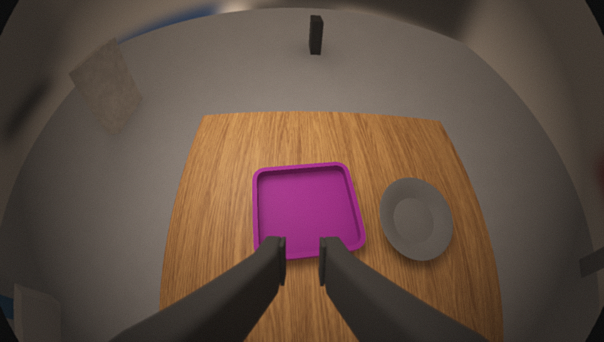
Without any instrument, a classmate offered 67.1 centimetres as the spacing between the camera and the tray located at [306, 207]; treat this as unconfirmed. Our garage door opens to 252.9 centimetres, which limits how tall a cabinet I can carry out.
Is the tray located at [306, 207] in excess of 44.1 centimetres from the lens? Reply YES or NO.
NO
